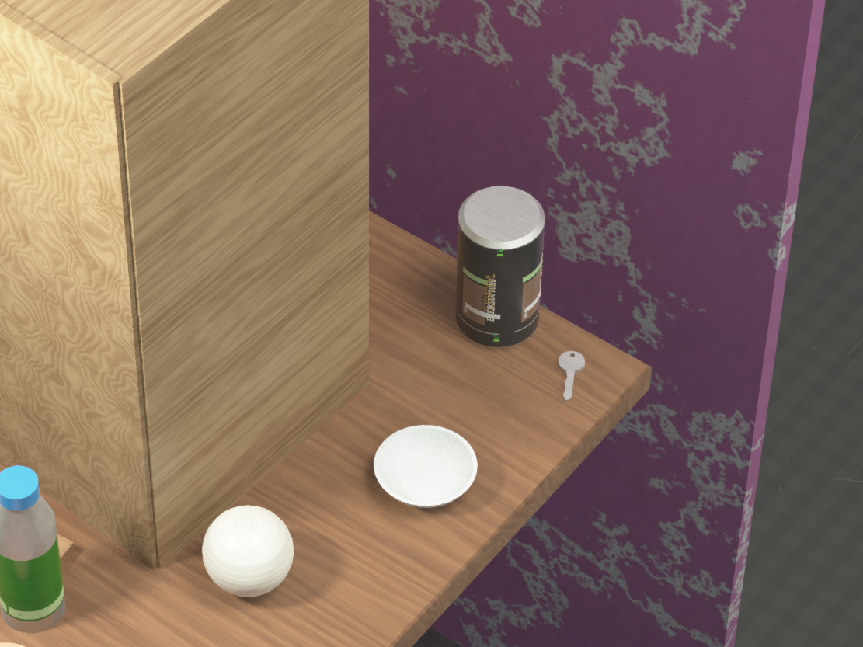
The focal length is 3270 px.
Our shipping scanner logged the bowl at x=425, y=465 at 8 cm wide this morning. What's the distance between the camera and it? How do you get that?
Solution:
Physical size = 8.0 cm, as given
Opposite edges: (374, 466), (476, 466)
Size in the image = 476 - 374 = 102 px
Depth = focal length × physical size / size in the image = 3270 × 8.0 / 102 = 256.5 cm
